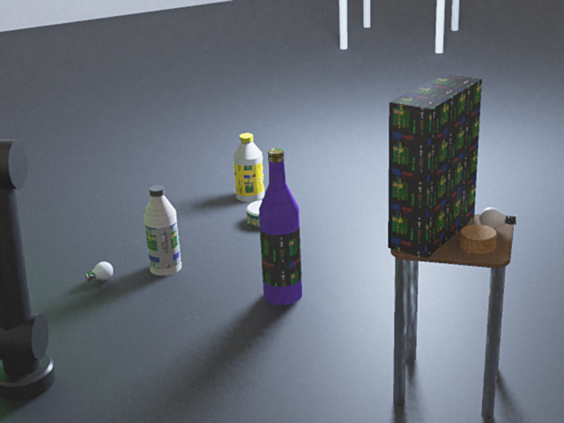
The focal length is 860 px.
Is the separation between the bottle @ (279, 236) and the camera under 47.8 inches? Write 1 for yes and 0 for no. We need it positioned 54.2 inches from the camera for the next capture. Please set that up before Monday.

0

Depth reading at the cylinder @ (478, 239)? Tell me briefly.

About 48 inches.

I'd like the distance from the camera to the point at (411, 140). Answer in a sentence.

The point at (411, 140) sits about 45.8 inches away.

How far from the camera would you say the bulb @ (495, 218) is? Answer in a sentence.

Its depth is about 50.3 inches.

